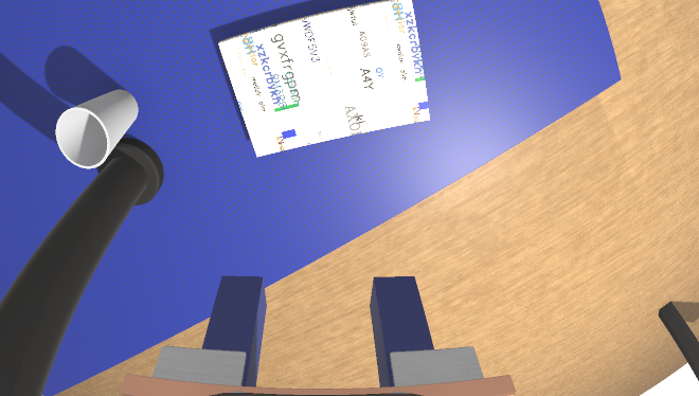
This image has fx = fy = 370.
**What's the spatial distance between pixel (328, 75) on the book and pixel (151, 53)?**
20 cm

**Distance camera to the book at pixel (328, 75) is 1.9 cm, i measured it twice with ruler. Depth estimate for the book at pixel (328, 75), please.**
It looks closer to 36.7 cm, so I'd double-check that 1.9 cm.

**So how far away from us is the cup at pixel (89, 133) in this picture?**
34.3 cm

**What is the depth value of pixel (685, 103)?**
110.7 cm

